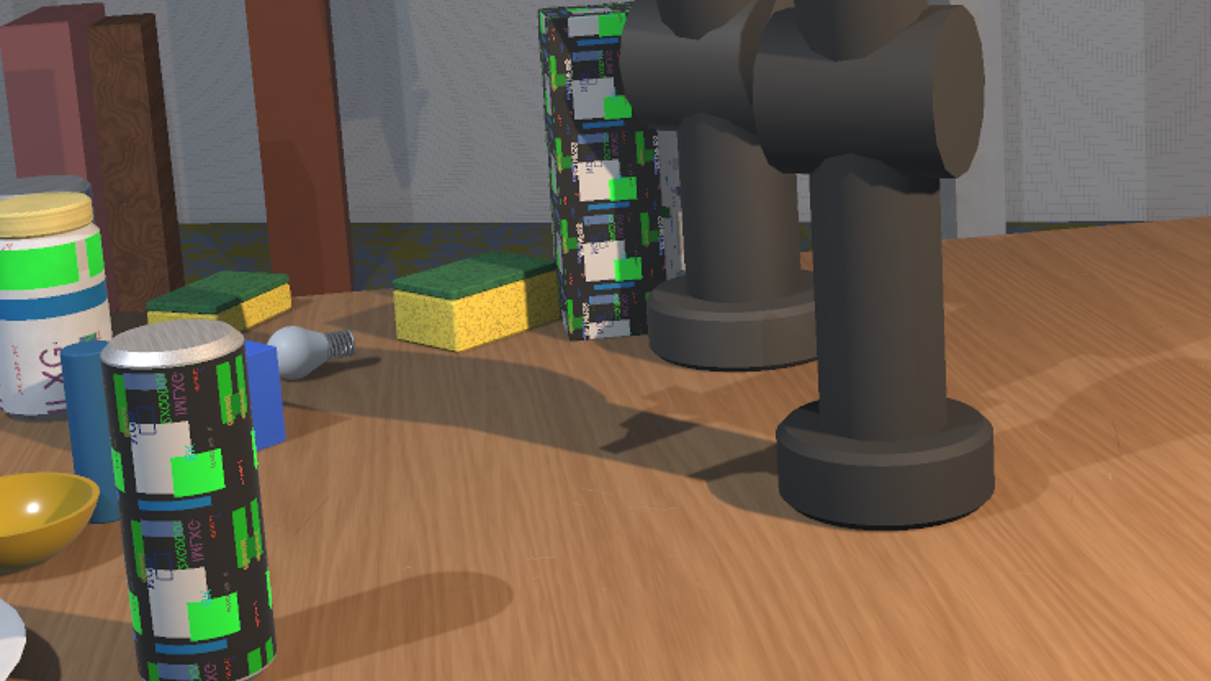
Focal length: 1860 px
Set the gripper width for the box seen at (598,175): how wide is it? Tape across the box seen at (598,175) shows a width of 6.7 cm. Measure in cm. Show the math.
Actual size = 6.7 cm, as given
There's nothing to calculate: the width is 6.7 cm.
